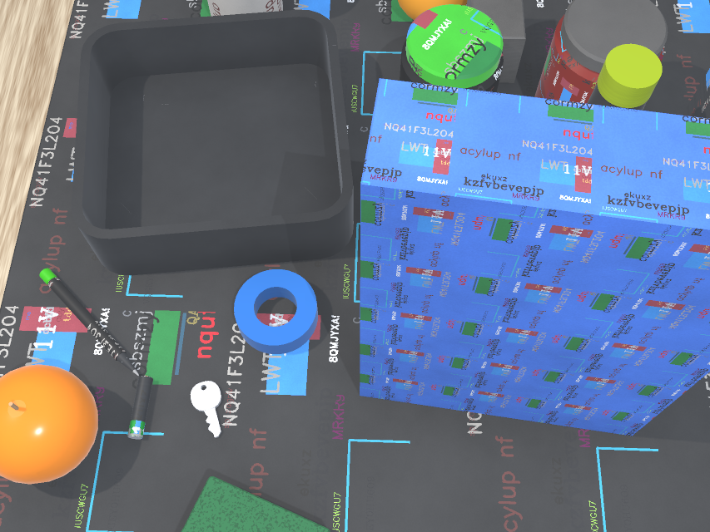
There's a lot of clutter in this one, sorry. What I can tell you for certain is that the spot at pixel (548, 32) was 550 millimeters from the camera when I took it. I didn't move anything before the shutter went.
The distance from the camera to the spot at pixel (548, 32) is 550 millimeters.
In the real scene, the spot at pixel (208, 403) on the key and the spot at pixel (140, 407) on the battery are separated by 35 millimeters, point to point.
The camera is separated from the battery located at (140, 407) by 431 millimeters.
